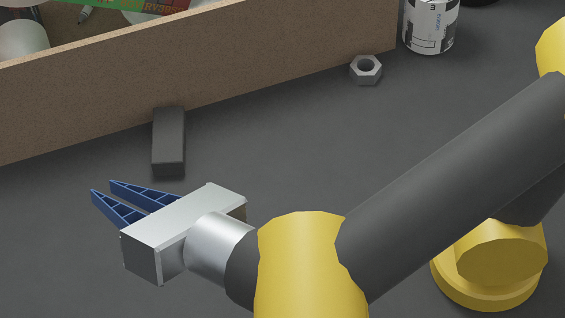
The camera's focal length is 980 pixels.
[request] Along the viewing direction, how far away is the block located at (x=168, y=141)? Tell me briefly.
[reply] It's roughly 126.5 centimeters from the lens.
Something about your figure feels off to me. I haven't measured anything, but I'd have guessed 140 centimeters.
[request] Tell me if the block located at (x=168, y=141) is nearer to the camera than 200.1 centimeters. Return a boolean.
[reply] true
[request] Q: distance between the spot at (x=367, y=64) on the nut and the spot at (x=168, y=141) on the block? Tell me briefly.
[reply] Approximately 30.3 centimeters.
